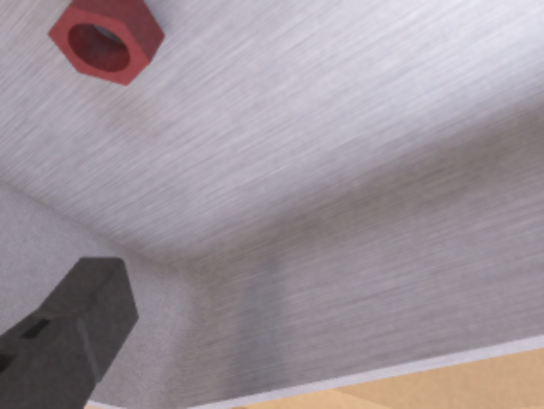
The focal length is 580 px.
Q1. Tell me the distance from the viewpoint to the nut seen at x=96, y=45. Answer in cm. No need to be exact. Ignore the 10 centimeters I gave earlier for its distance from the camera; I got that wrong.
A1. About 9 centimeters.

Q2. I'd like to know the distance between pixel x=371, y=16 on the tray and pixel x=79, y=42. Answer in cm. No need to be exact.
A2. About 4 centimeters.

